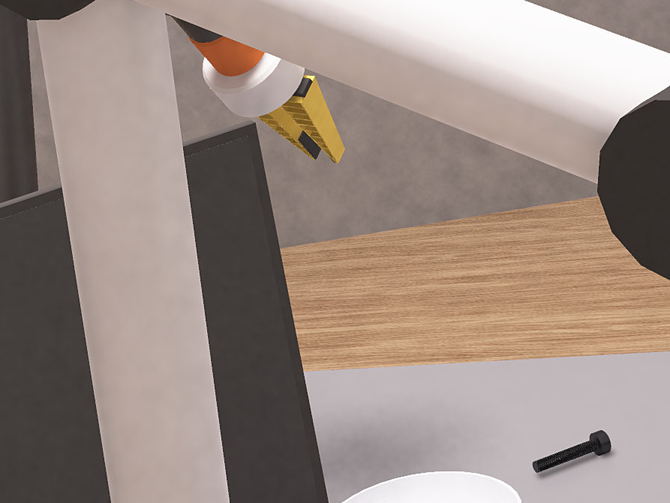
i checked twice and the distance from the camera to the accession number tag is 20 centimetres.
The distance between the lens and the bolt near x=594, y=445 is 211 centimetres.
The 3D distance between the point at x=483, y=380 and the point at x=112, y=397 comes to 95.6 centimetres.
